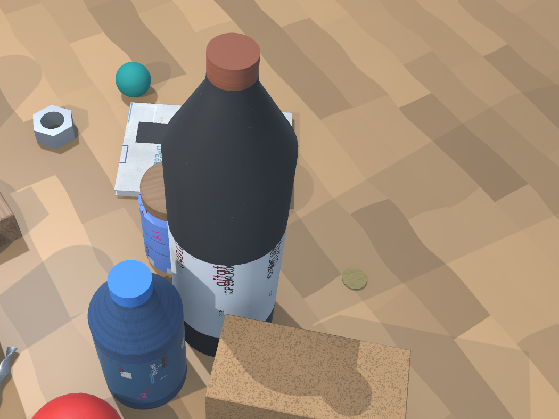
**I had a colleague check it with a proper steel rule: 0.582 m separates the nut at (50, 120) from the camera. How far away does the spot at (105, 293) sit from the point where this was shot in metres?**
0.391

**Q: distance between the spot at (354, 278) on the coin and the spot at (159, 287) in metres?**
0.176

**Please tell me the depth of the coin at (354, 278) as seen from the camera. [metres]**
0.523

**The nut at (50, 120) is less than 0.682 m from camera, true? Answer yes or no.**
Yes.

